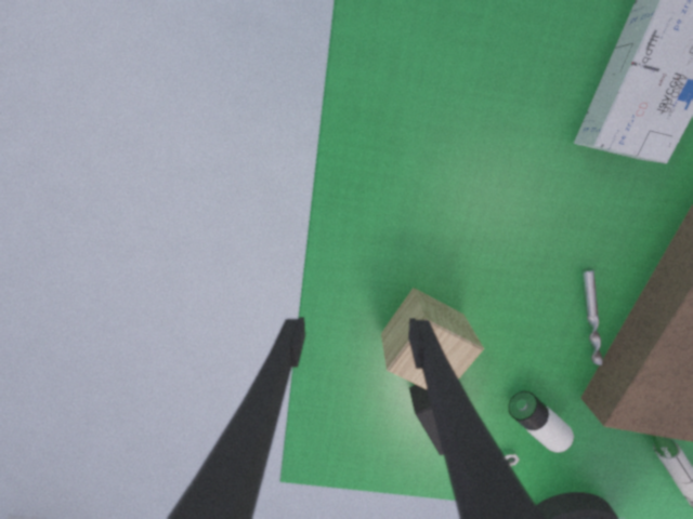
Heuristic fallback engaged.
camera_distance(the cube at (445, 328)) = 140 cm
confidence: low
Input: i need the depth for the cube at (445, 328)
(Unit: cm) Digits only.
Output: 23.1
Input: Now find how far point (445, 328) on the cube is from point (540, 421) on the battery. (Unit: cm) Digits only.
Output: 13.4
